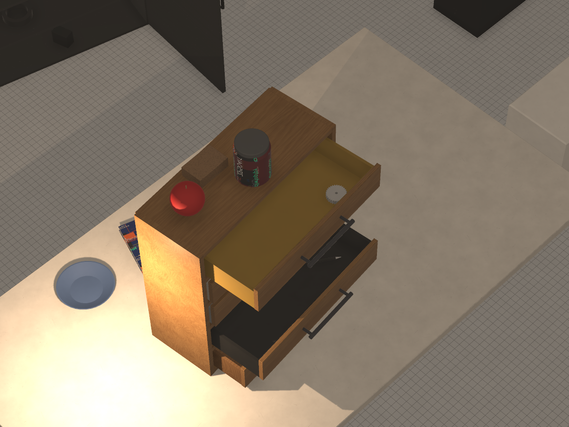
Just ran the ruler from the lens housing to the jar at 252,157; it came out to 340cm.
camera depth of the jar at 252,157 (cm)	340
